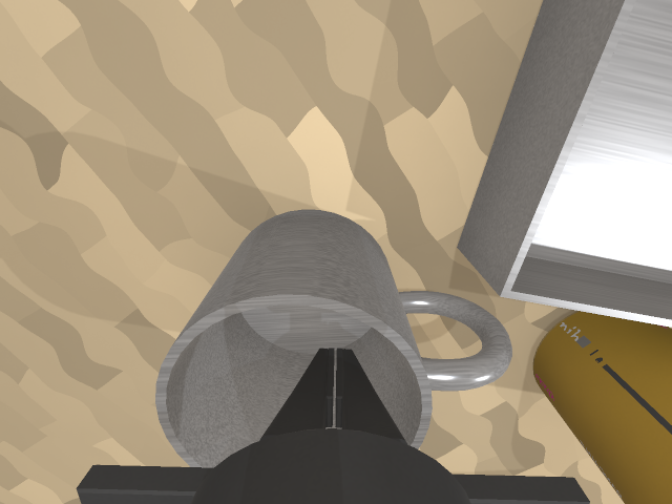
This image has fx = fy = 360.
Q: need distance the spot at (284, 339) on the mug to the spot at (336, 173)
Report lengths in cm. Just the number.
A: 8.9
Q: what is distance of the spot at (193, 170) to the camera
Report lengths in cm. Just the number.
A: 15.7
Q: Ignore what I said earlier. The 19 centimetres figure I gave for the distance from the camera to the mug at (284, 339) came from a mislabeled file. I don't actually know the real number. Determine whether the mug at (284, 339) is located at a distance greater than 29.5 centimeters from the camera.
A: No.
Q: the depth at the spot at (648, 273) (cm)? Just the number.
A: 17.3
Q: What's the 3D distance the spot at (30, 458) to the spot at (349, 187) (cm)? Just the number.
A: 26
